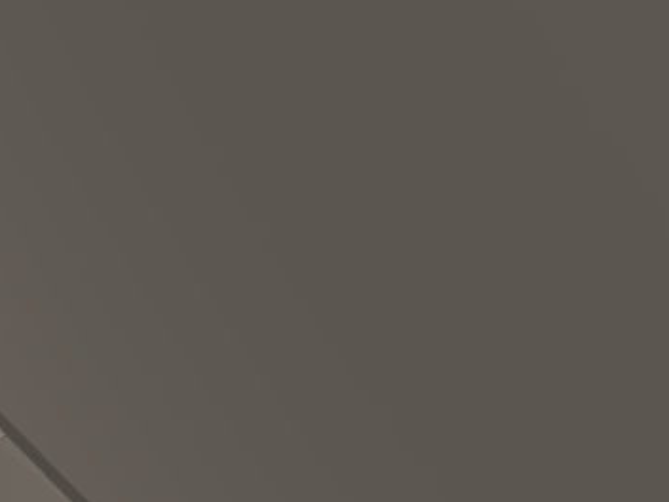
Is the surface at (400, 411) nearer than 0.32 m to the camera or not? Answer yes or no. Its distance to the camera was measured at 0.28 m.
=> yes
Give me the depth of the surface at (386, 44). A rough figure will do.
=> The depth is 0.24 m.
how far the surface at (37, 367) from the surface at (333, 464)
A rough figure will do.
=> Straight line: 0.11 m.
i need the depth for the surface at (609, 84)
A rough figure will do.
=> 0.21 m.
